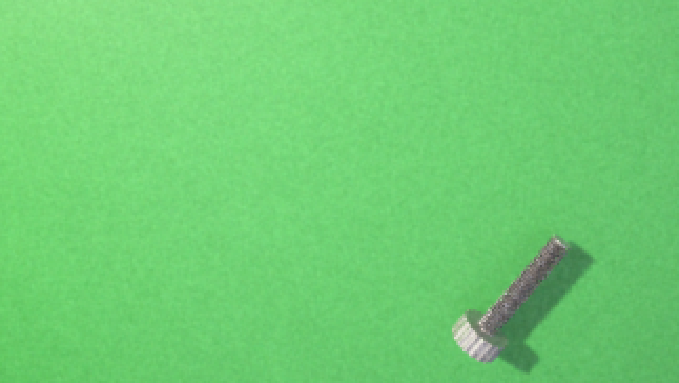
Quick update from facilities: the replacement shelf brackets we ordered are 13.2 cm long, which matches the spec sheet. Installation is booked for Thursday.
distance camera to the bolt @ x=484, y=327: 45.1 cm
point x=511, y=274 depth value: 46 cm
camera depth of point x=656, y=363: 48.3 cm
